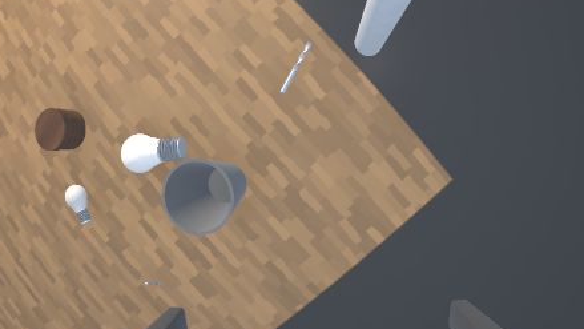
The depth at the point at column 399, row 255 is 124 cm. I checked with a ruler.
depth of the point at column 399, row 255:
124 cm.
